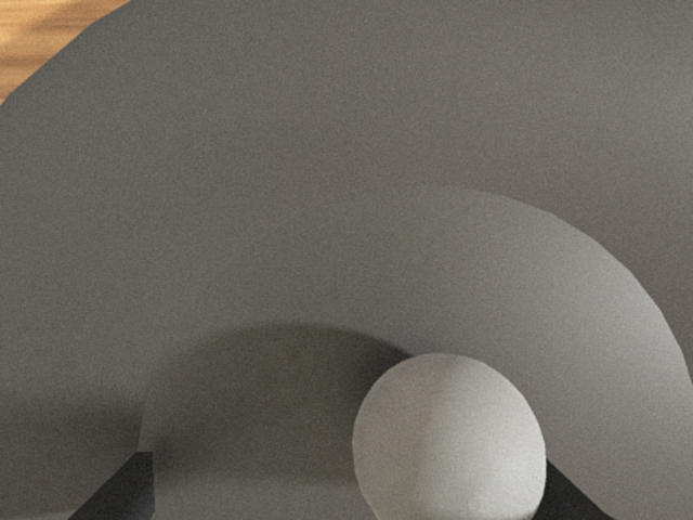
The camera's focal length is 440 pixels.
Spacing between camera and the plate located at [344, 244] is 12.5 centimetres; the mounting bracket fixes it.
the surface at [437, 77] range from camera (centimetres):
11.5
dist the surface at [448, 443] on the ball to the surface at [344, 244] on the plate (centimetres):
6
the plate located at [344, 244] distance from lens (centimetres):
12.5
